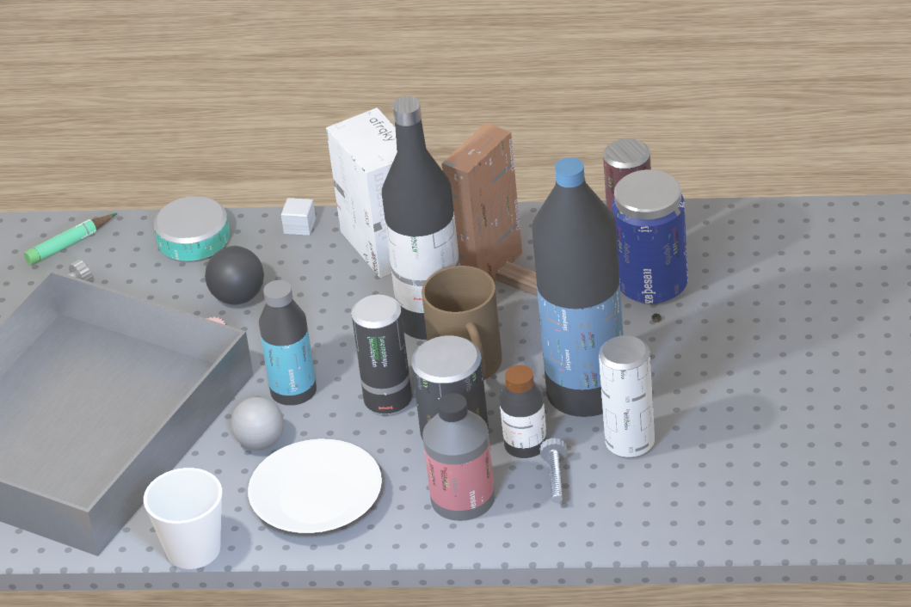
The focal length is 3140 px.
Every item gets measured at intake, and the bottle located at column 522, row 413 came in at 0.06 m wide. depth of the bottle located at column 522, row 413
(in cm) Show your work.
True size ~ 6.0 cm (your figure)
Opposite edges: (500, 413), (543, 409)
Size in pixels = sqrt((543 - 500)**2 + (413 - 409)**2) = 43 px
Depth = focal length * true size / size in pixels = 3140 * 6.0 / 43 = 438.1 cm
